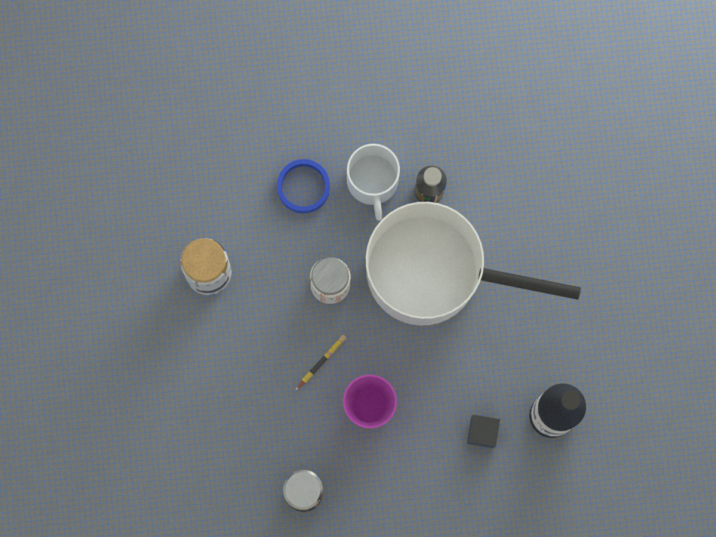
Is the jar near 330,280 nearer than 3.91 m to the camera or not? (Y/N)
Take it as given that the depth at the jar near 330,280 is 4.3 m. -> N
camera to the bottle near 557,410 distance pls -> The depth is 4.11 m.
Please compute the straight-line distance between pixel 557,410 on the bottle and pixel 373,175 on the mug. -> It comes to 0.71 m.
